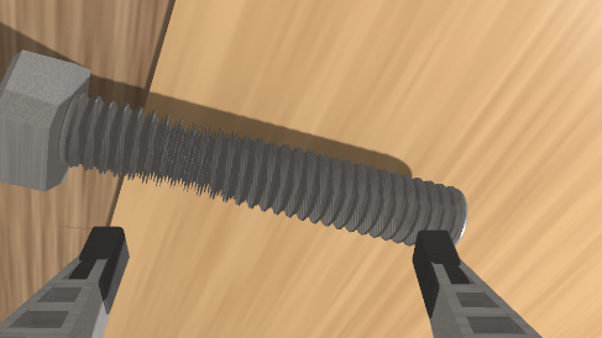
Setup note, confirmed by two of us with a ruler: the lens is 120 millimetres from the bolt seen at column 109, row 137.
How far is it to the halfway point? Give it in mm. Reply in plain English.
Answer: Going by the figure you gave, it's 60 millimetres.
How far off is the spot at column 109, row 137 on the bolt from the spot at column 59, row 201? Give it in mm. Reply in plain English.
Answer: 53 millimetres
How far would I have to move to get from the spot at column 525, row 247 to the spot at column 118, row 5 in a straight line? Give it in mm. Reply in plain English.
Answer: It comes to 151 millimetres.
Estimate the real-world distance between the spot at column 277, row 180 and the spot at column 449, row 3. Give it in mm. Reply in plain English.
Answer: I get 62 millimetres.
